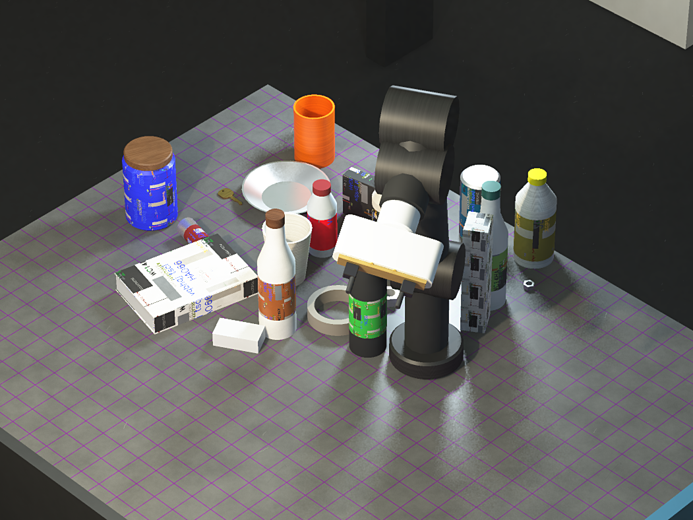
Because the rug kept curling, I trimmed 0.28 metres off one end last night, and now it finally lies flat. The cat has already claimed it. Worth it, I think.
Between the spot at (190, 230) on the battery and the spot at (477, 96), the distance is 1.6 metres.
